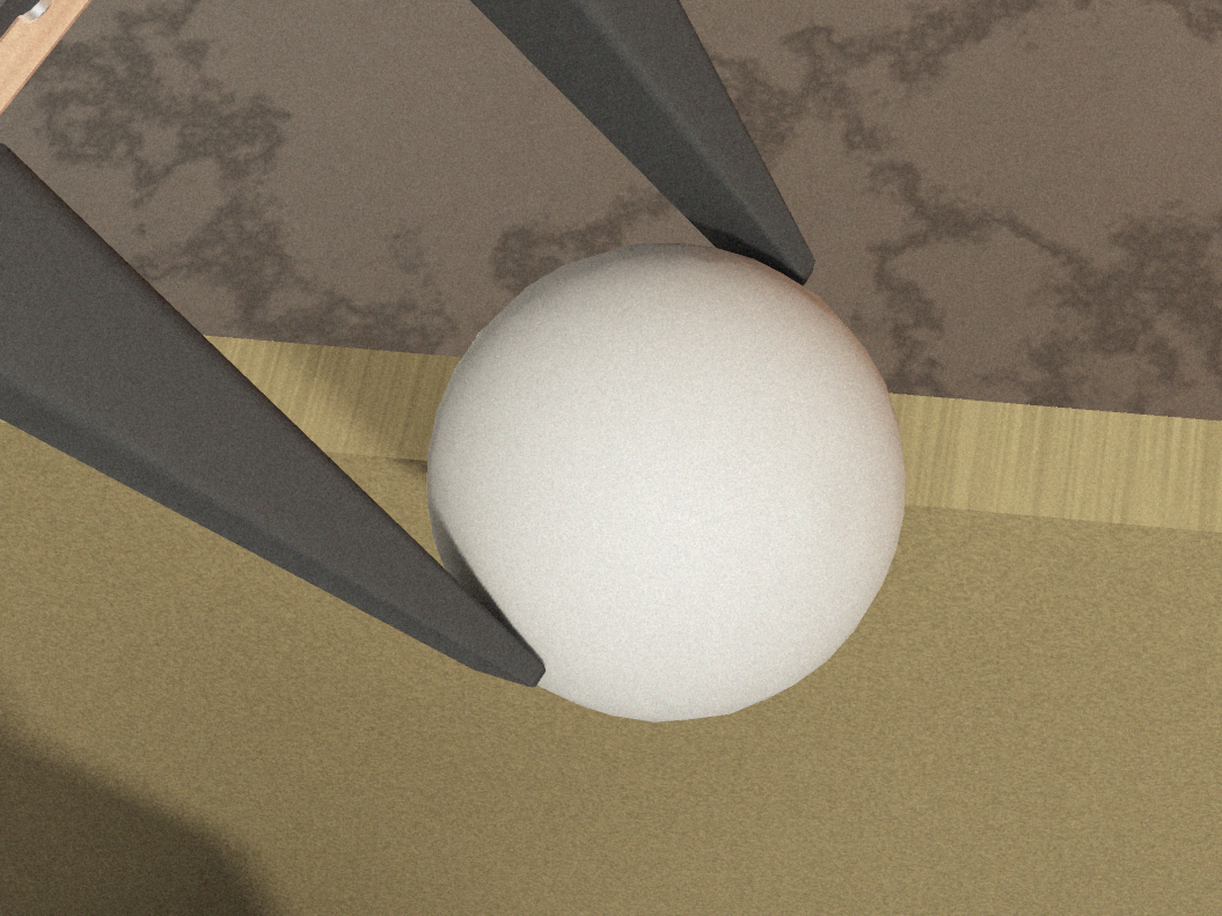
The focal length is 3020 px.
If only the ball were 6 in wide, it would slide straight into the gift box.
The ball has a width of 2.4 in.
